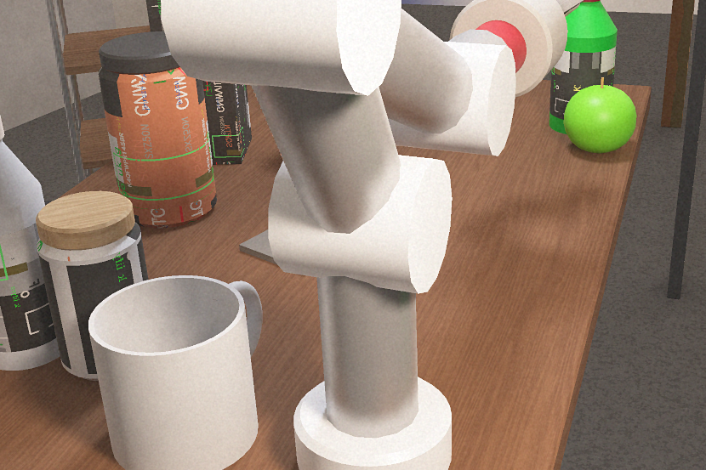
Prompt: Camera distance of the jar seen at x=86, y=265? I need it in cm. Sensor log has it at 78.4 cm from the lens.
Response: 78.4

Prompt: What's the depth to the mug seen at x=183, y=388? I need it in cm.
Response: 68.9

